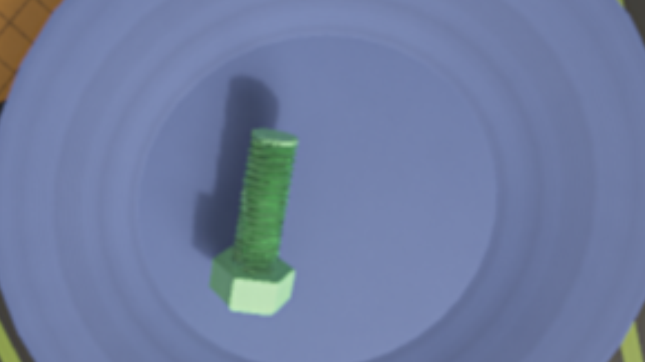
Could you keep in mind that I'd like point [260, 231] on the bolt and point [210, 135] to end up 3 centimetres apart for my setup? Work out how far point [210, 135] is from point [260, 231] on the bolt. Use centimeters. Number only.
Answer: 4
